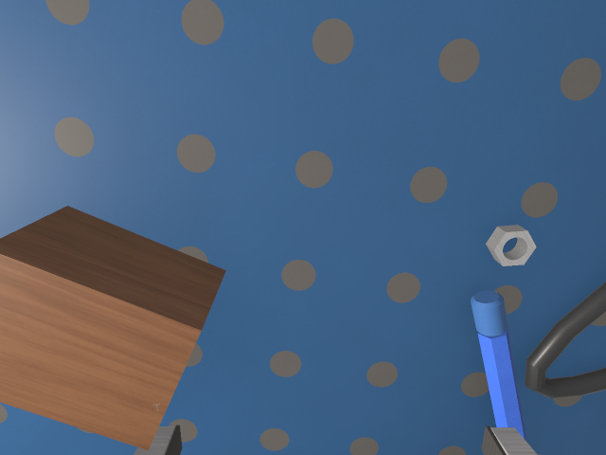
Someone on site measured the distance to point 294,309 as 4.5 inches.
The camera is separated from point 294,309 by 4.5 inches.
